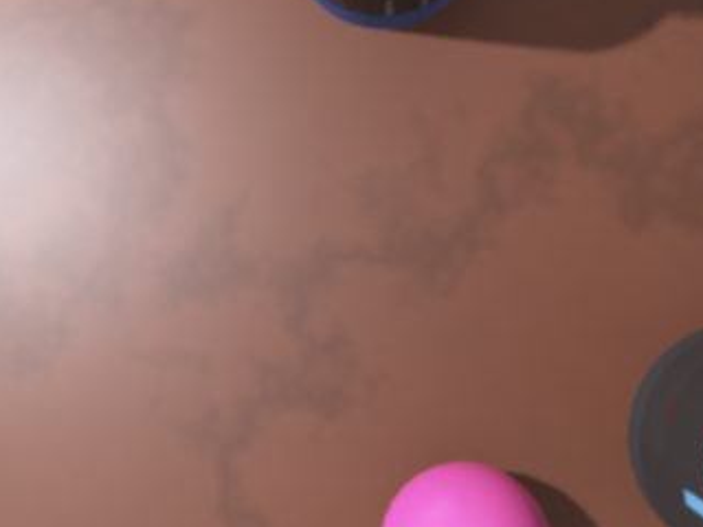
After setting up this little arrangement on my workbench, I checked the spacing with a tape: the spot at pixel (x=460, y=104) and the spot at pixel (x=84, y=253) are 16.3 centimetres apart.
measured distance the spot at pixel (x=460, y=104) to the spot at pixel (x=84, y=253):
16.3 centimetres
